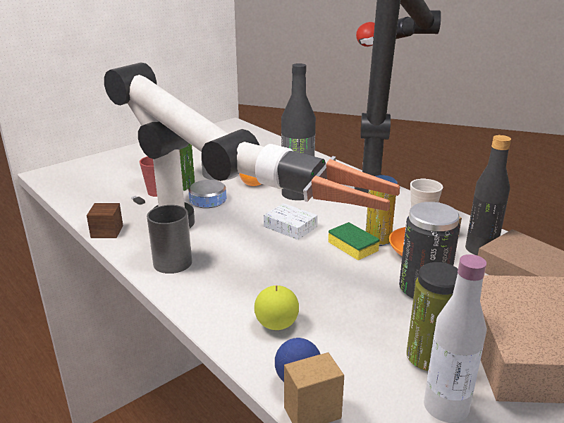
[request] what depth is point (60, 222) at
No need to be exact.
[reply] I'd estimate 126 cm.
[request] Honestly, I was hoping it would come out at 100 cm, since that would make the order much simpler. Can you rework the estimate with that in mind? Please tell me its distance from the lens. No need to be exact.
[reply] 126 cm, roughly.
